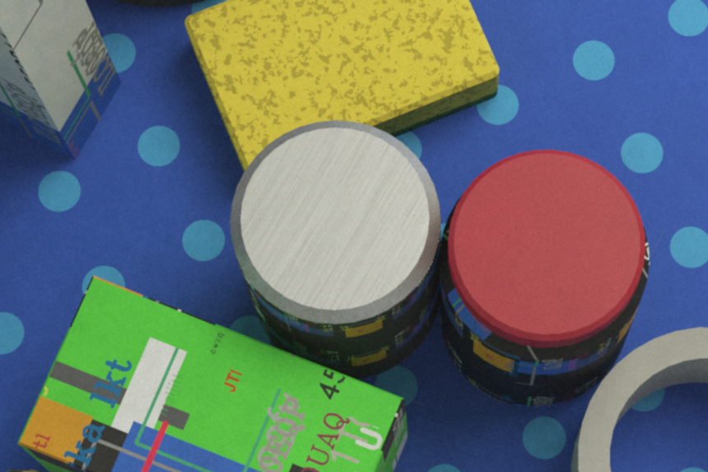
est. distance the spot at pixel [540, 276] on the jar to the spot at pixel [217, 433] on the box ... 12.9 cm.
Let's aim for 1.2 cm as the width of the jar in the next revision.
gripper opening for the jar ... 7.3 cm.
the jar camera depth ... 77 cm.
